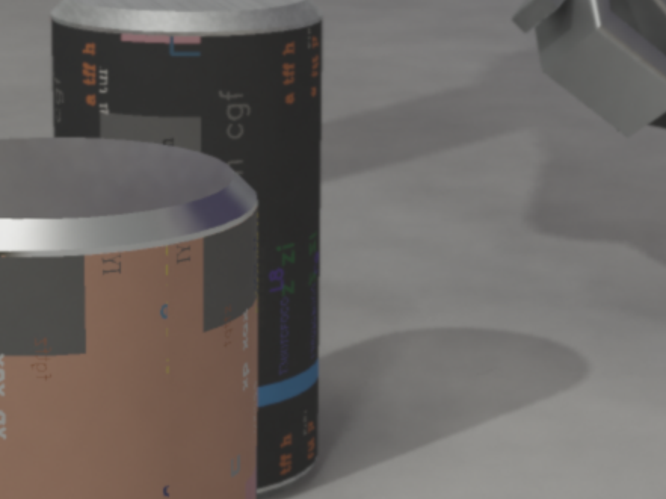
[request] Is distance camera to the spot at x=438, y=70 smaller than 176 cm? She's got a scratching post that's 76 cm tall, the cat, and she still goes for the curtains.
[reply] Yes.
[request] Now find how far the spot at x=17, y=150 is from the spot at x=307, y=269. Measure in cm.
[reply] I'd say 13.7 cm.
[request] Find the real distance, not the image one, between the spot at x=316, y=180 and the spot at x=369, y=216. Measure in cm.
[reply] Looks like 29.8 cm.
